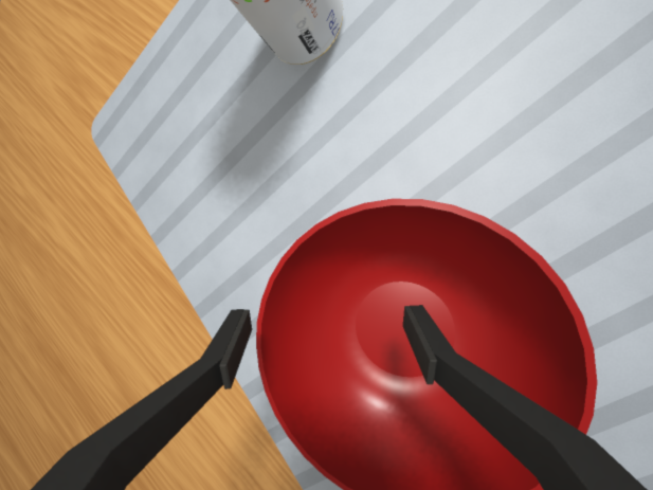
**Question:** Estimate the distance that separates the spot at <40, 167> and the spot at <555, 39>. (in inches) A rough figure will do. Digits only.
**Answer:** 17

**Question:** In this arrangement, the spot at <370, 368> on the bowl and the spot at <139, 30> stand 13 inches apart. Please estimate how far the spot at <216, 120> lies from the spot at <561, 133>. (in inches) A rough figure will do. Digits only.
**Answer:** 9

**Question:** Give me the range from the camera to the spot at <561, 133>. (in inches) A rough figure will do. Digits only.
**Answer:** 6

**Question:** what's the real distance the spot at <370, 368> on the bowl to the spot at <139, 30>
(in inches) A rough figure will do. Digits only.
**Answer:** 13

